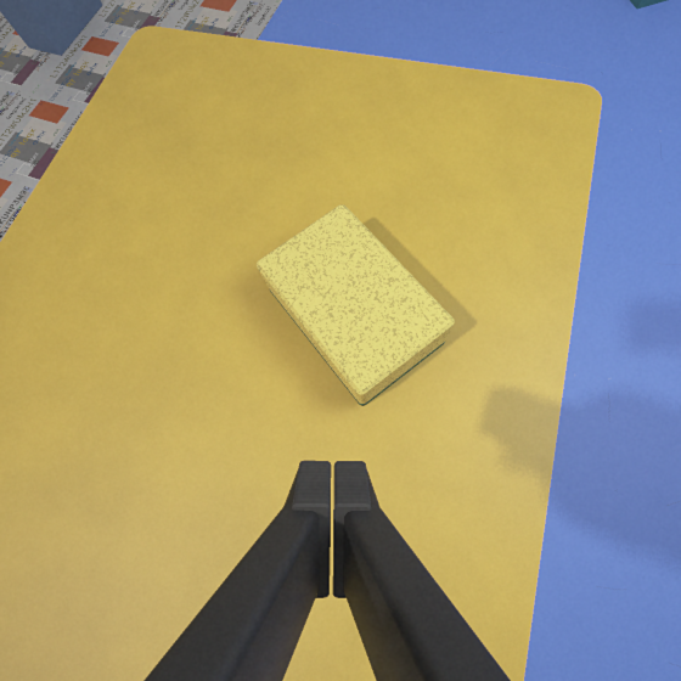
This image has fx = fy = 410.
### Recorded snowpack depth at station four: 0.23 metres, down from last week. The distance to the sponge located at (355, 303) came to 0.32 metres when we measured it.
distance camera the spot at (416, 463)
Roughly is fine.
0.32 metres.

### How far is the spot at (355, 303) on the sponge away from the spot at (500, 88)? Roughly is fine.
0.32 metres.

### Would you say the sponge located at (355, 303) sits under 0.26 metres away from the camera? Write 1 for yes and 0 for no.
0

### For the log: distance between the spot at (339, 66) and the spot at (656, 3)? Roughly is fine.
0.37 metres.

